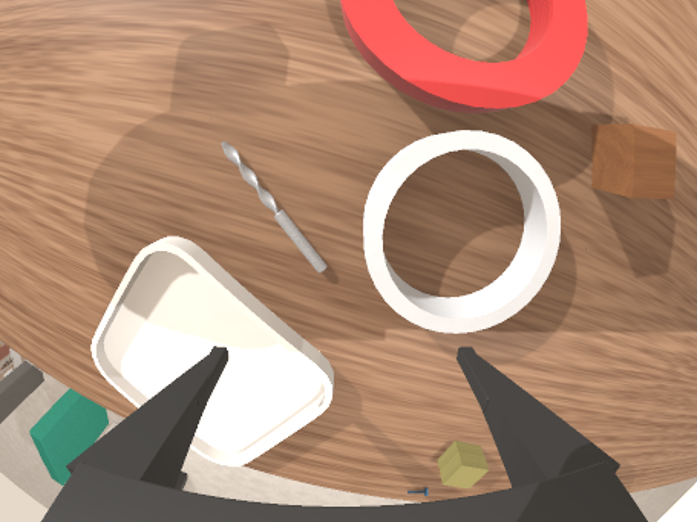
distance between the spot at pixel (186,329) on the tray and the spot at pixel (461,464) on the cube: 7.6 inches
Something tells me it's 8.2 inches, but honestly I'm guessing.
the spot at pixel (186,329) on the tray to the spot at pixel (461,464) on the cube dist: 7.6 inches
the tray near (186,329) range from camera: 7.2 inches
